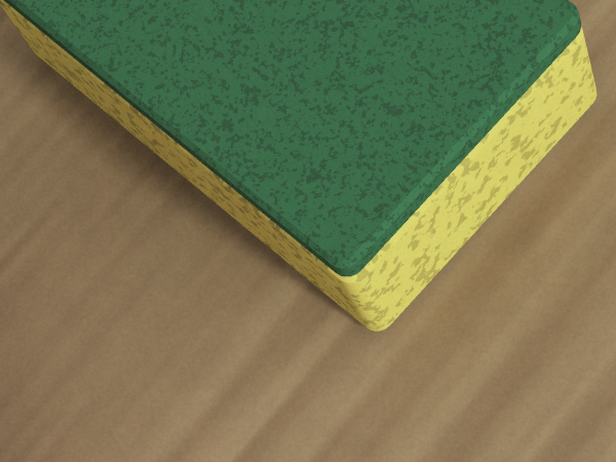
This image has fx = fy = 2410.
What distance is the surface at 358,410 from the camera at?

about 43.4 centimetres

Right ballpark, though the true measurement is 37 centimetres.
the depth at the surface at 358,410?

37 centimetres

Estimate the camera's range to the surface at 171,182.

about 39.1 centimetres

